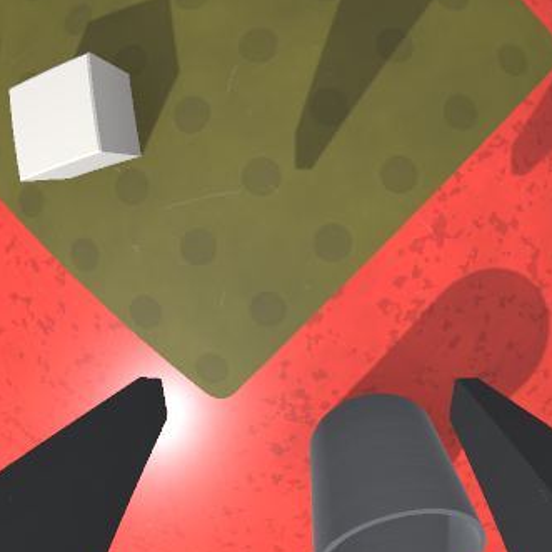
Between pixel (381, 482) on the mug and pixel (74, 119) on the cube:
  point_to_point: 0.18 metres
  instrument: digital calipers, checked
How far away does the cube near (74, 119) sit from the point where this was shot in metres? 0.131 metres
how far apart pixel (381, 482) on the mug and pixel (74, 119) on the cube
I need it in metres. 0.18 metres
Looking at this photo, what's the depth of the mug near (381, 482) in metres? 0.132 metres
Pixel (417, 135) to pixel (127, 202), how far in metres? 0.137 metres
